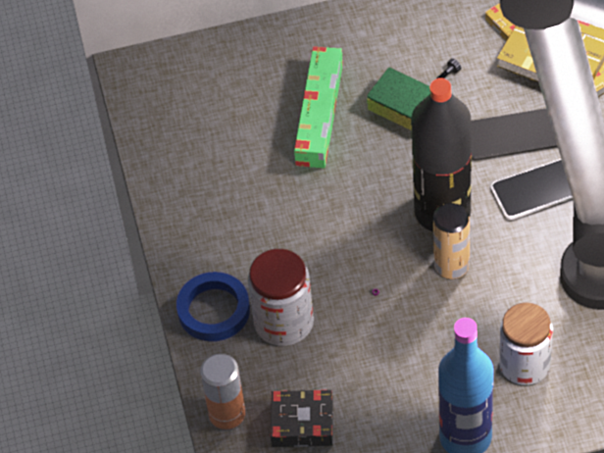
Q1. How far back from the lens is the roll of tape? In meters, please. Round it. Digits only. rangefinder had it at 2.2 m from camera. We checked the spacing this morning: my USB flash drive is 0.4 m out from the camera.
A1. 2.2

